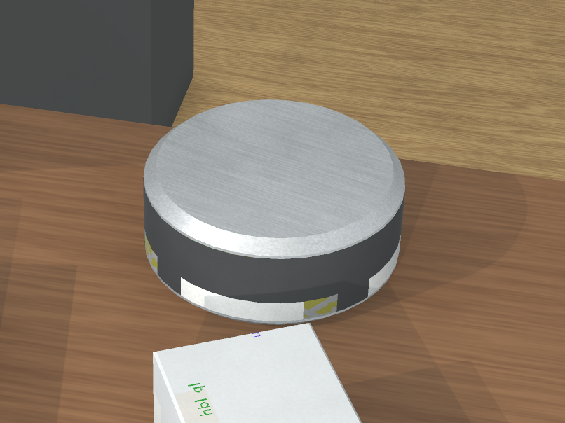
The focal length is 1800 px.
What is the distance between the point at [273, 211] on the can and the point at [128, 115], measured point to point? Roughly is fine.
133 cm

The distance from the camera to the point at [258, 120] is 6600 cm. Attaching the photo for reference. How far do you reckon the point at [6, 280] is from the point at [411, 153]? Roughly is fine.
140 cm

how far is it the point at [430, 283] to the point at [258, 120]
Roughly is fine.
8 cm

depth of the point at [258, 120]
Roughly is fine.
Roughly 60 cm. The 6600 cm figure must have the wrong number or unit.

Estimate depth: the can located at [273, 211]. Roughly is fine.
56 cm

